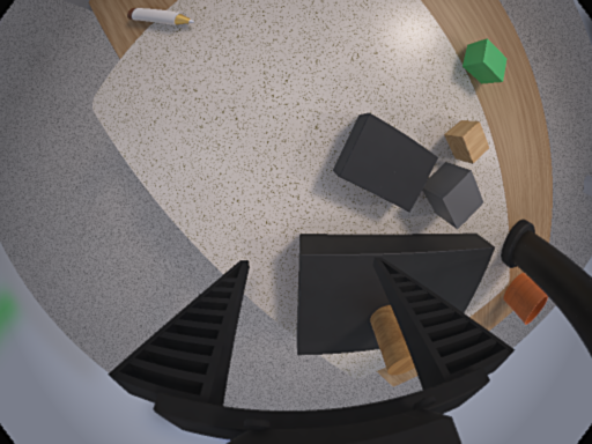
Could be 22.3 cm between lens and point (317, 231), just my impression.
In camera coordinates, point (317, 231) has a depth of 24.3 cm.
